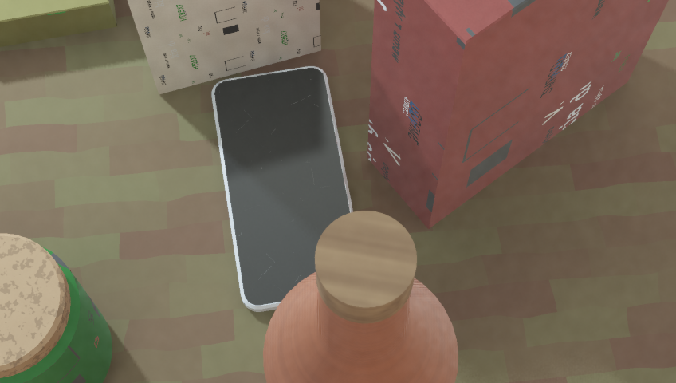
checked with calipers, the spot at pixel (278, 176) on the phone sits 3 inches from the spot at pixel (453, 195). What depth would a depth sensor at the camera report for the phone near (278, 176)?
18.7 inches
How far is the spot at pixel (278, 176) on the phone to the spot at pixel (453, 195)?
3 inches
